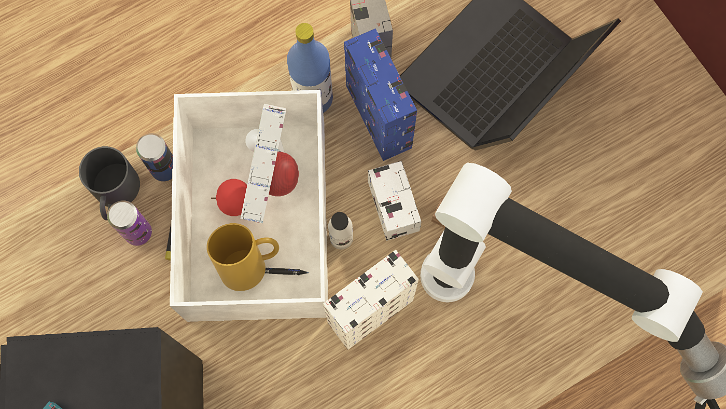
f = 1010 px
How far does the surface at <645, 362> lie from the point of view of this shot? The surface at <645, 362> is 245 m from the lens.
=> Roughly 245 centimetres. The 245 m figure must have the wrong number or unit.
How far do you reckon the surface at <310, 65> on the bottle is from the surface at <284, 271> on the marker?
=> Roughly 39 centimetres.
